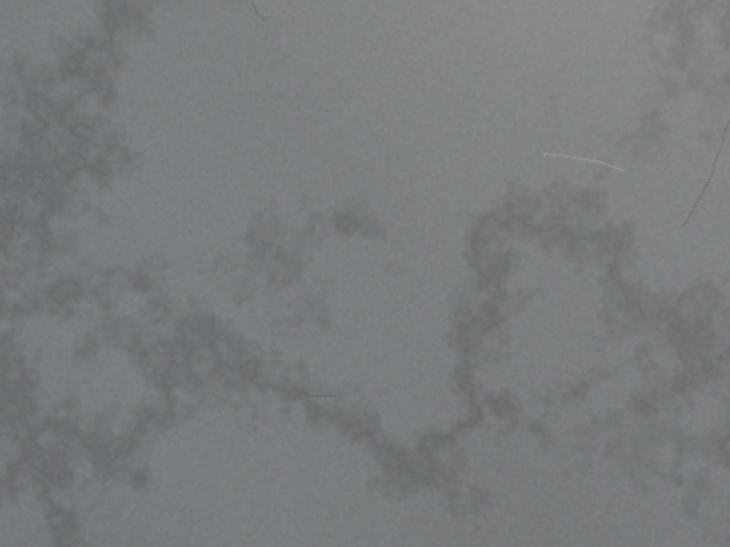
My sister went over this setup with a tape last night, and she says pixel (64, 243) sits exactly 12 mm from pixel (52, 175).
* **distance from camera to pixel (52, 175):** 156 mm.
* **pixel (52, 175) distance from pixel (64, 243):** 12 mm.
